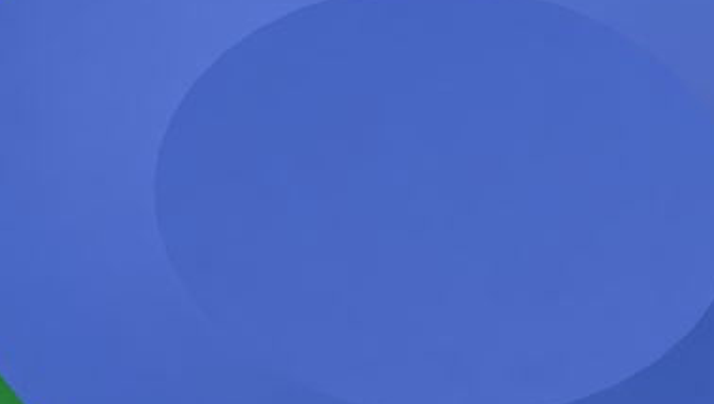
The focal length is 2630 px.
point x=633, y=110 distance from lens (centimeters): 56.9
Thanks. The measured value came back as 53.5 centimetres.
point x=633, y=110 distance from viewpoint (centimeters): 53.5
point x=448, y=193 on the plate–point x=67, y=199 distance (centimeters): 7.5
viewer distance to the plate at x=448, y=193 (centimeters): 51.8
